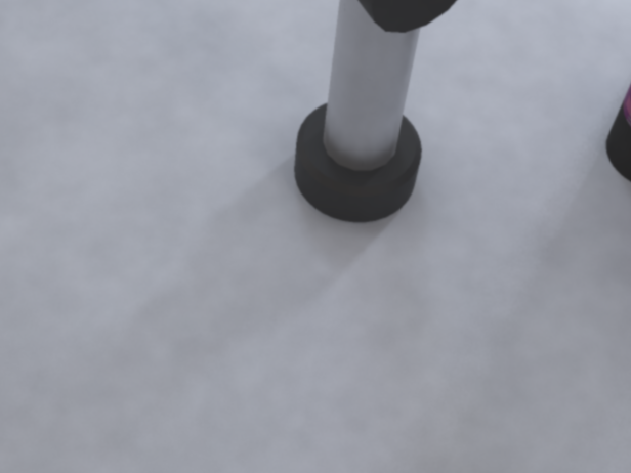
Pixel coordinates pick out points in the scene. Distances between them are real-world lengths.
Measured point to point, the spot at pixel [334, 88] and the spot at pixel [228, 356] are 0.159m apart.
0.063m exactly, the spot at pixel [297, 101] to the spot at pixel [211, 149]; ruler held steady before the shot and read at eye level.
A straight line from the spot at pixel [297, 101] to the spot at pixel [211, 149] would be 0.063m long.
